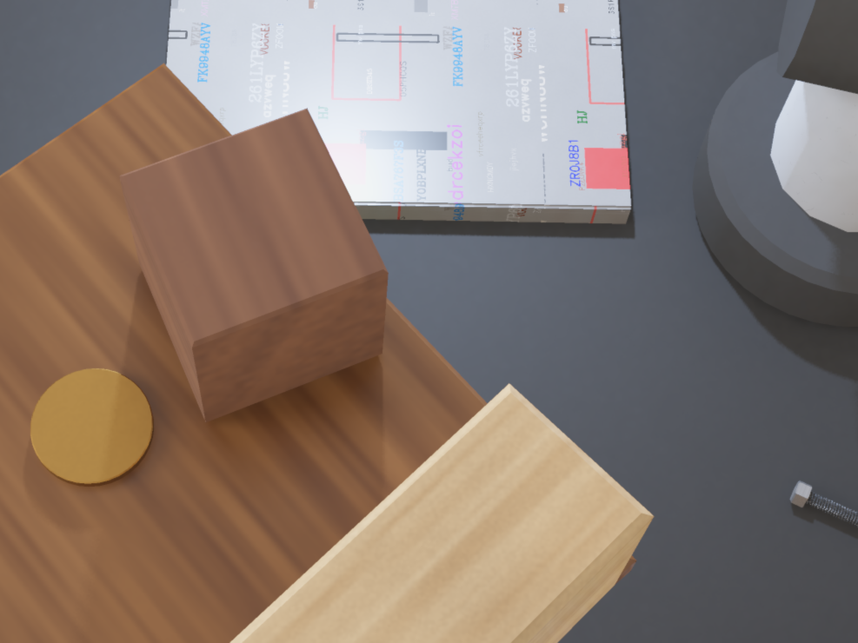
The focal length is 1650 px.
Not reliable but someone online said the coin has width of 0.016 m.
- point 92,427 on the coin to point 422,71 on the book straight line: 0.395 m
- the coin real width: 0.02 m
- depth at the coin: 0.272 m
